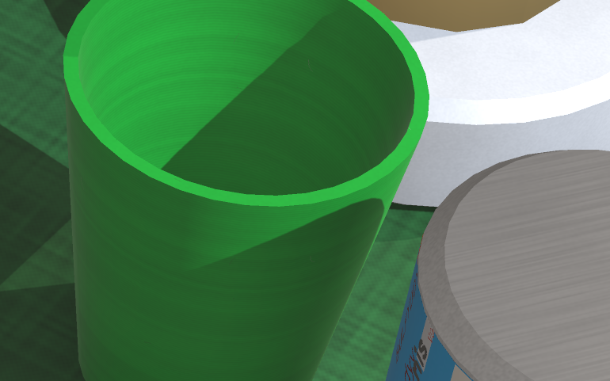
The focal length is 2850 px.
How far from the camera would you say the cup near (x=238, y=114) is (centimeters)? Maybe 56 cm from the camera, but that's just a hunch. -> About 62 cm.
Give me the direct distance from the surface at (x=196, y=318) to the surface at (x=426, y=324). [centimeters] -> About 8.4 cm.
